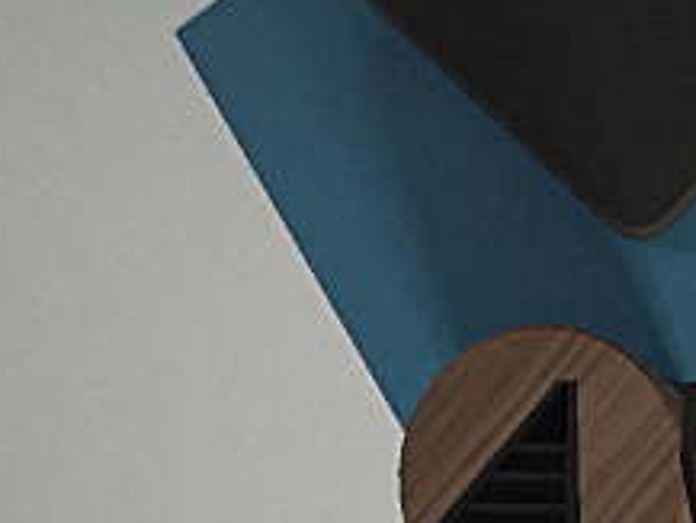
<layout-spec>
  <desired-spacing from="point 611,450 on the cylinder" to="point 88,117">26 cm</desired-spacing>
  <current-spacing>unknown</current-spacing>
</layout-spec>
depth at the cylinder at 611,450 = 14.7 cm
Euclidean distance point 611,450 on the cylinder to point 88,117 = 20.9 cm
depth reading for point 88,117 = 30.1 cm
